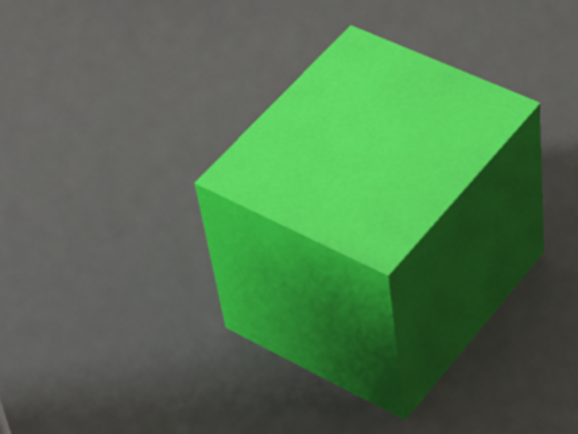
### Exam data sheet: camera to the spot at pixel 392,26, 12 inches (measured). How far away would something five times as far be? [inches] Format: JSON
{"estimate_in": 60}

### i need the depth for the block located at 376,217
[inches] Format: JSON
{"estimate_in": 9.4}

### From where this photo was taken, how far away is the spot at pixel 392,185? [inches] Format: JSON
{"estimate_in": 9.6}

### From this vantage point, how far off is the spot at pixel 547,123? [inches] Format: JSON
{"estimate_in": 11.3}

